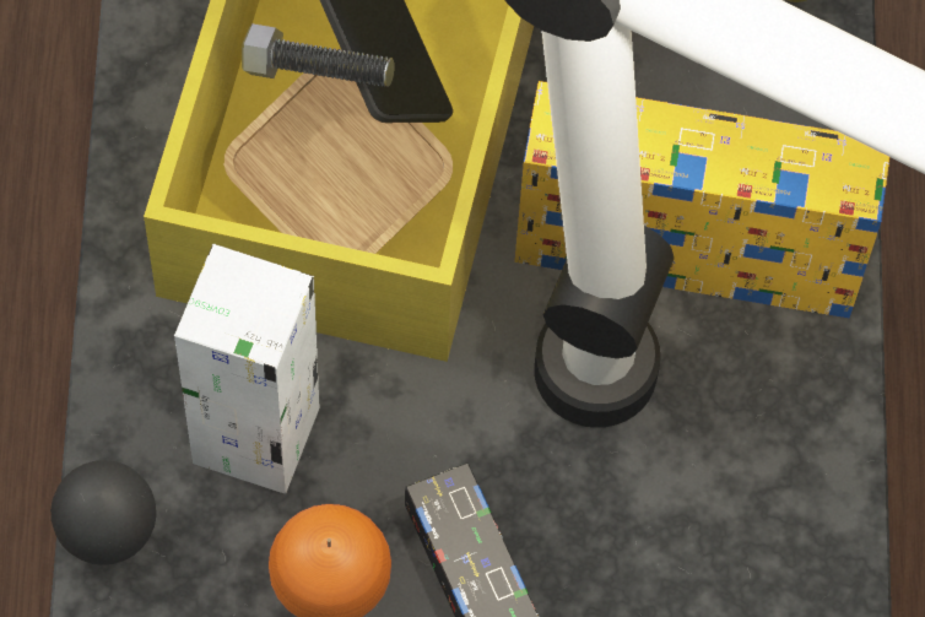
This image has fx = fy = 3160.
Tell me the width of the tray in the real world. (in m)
0.12 m.
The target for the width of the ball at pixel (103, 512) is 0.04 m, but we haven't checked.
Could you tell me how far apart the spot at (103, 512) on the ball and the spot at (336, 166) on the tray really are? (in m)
0.3 m.
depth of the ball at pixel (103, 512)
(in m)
1.98 m.
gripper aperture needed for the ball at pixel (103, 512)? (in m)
0.06 m.
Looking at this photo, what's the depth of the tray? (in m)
2.12 m.
